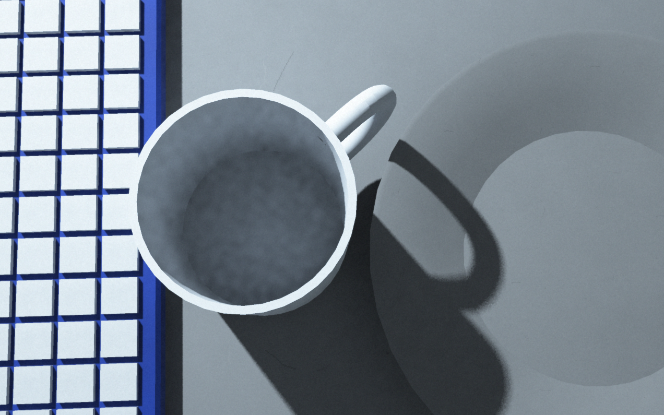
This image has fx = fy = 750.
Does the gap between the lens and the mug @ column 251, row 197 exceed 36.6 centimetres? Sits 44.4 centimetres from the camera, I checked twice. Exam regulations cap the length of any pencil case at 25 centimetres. yes
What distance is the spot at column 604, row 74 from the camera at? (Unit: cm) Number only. 44.5
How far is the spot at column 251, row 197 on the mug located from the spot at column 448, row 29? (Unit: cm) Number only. 16
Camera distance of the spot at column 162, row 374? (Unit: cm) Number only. 42.4
